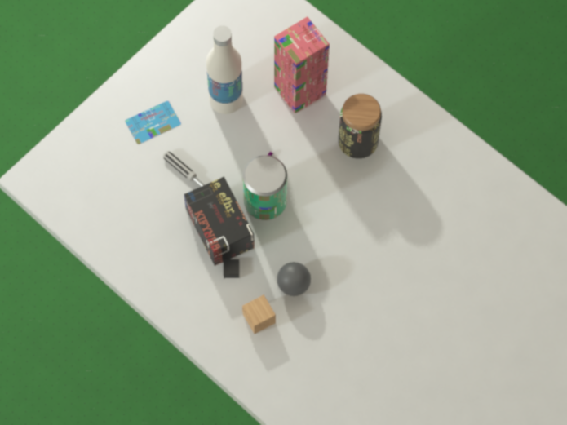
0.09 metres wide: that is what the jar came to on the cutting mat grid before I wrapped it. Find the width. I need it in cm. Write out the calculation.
Physical size = 9.0 cm (from the question)
No estimate is needed, so the answer is 9.0 cm.
